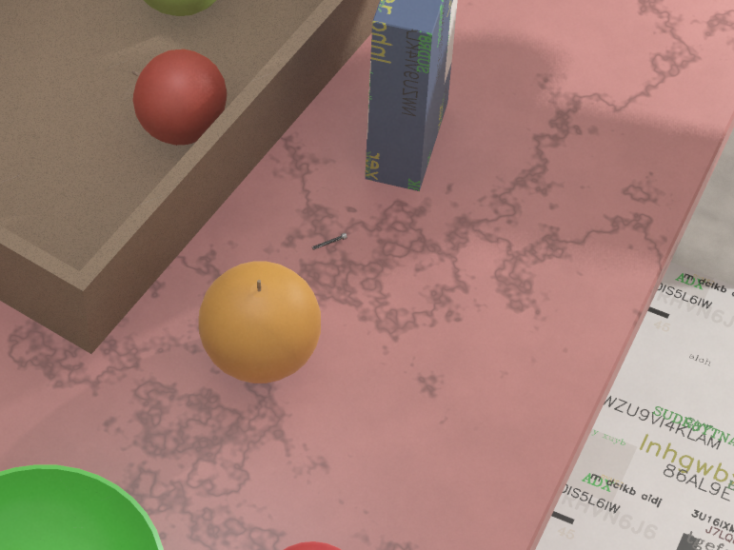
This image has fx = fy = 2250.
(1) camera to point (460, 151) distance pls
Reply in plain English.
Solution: Its depth is about 5.3 feet.
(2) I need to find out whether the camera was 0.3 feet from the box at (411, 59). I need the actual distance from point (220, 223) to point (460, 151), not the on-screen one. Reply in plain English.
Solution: Estimated: 0.6 feet.
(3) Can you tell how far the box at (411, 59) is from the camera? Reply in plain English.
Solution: Maybe 4.9 feet.
